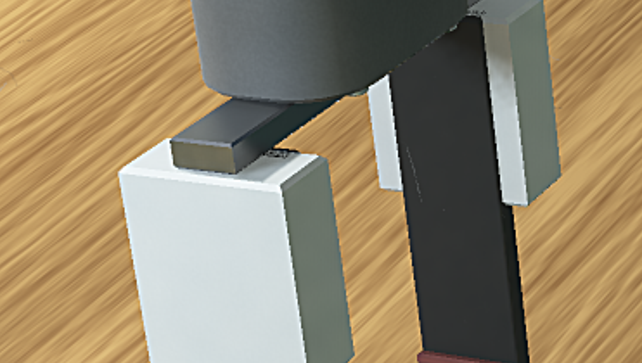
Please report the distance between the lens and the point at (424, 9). ~488 mm
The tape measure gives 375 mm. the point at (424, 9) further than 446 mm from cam nope
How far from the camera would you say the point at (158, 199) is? ~361 mm
